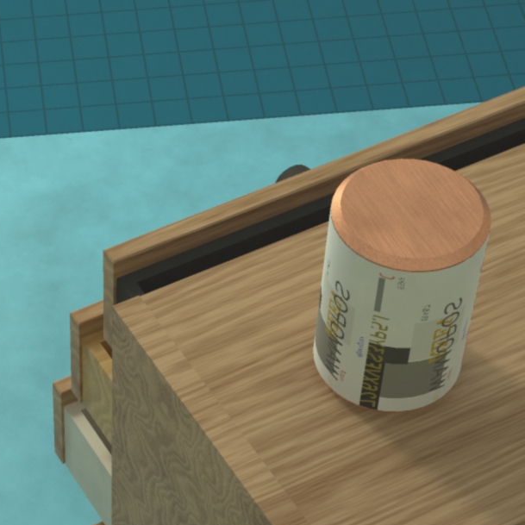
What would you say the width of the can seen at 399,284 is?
73 mm.
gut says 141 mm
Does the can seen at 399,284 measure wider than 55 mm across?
Yes.
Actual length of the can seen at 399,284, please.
126 mm.
